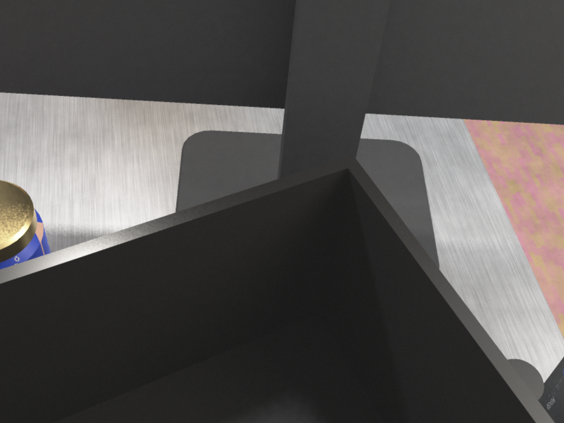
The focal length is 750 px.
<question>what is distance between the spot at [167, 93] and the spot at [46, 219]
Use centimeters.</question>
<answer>16.6 cm</answer>
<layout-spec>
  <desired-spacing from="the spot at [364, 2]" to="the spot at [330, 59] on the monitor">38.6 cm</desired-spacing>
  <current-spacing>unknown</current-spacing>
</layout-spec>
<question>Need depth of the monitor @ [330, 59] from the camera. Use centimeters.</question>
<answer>49 cm</answer>
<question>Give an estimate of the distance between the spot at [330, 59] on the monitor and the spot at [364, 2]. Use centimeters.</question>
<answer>4.7 cm</answer>
